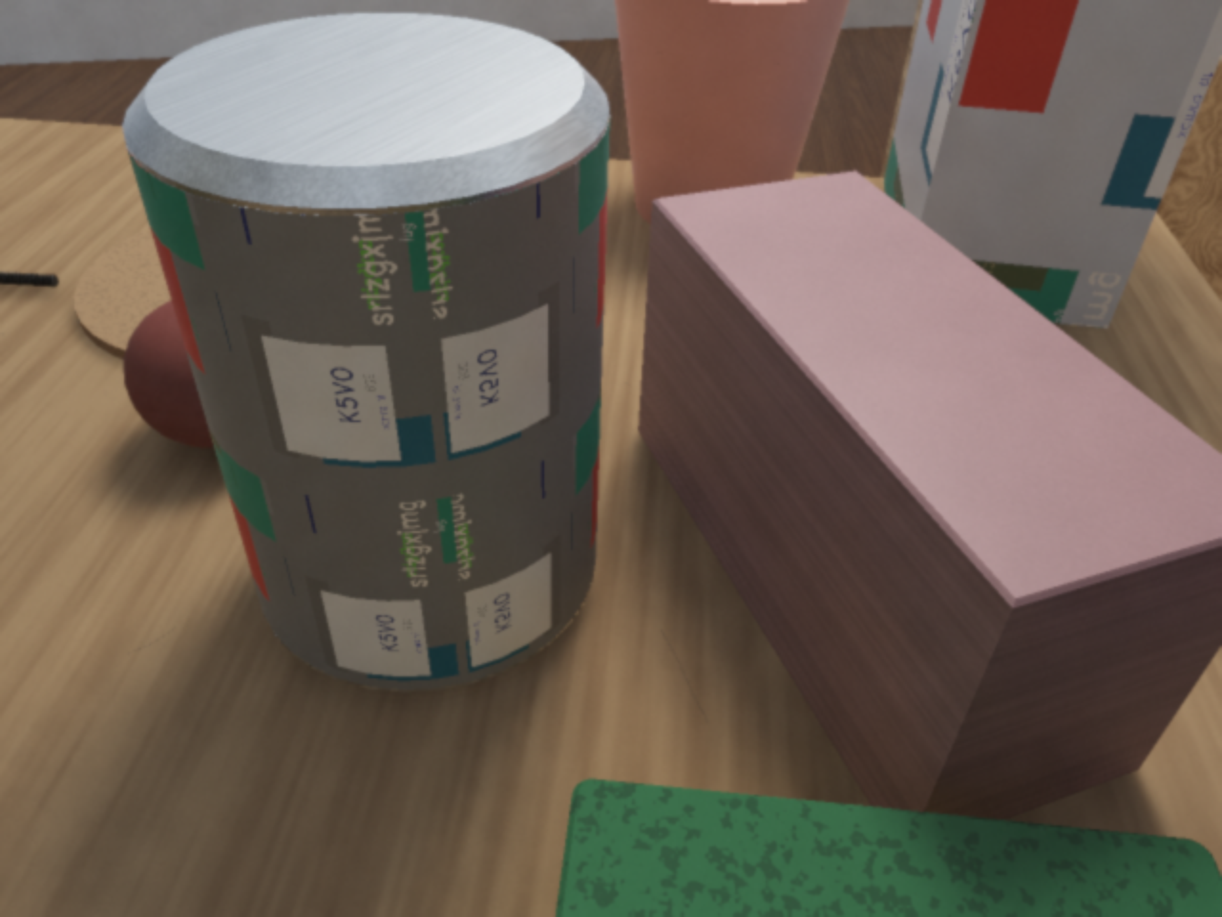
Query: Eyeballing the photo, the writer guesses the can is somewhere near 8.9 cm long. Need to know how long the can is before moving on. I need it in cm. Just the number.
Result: 12.4
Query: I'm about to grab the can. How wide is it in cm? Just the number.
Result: 6.8
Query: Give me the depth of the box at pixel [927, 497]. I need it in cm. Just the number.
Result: 14.7
